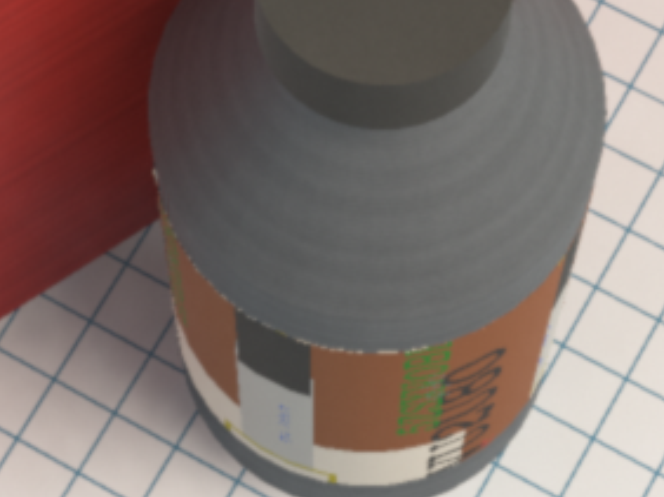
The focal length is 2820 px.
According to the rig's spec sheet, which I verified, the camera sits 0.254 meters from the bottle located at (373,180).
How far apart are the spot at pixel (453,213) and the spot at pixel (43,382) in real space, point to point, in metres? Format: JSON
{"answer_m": 0.092}

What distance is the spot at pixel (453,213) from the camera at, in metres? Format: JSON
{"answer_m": 0.258}

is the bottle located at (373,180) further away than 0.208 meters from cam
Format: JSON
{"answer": true}

